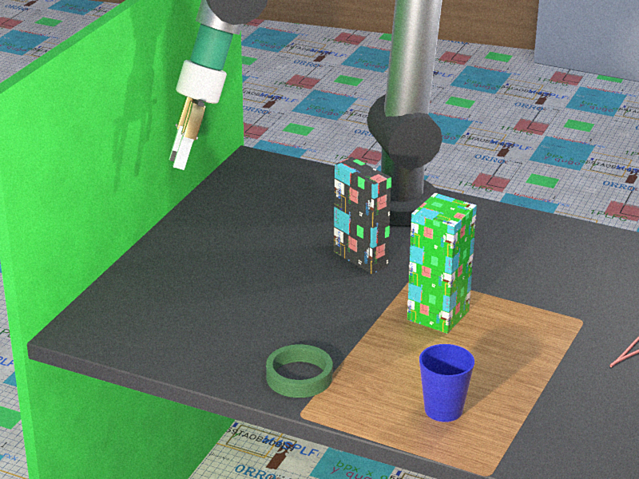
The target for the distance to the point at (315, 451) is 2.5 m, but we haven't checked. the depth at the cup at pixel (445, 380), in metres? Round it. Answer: 1.9 m
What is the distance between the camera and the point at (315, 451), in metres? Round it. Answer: 2.8 m
